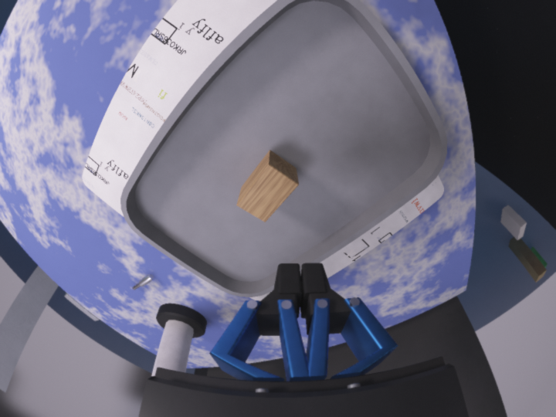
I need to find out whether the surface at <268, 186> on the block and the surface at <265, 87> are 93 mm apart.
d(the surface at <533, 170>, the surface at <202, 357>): 909 mm
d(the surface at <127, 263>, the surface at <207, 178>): 202 mm
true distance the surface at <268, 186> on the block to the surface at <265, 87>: 78 mm
